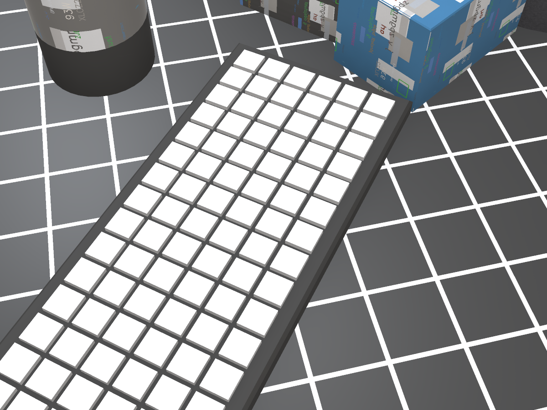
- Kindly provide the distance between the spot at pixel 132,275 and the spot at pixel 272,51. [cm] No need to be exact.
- 21 cm
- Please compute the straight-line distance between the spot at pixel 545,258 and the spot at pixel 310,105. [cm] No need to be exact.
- 17 cm
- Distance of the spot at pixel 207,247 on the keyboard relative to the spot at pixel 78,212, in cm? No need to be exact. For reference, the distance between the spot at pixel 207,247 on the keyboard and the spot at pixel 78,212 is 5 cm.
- 5 cm
